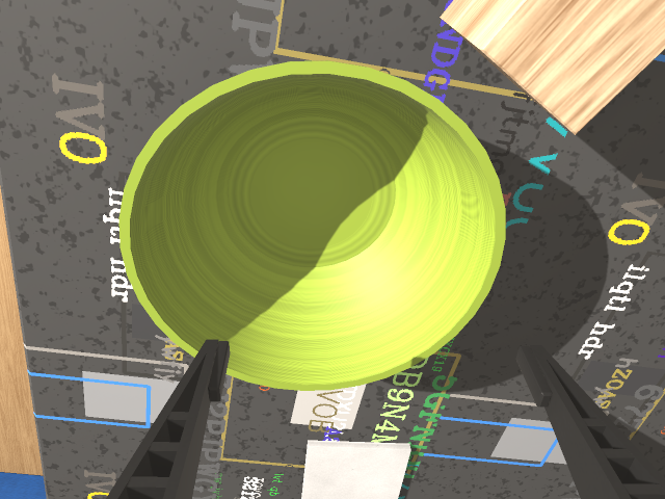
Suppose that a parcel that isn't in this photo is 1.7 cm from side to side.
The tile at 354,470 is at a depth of 28 cm.
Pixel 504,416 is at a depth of 27 cm.
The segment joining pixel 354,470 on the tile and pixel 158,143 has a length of 21 cm.
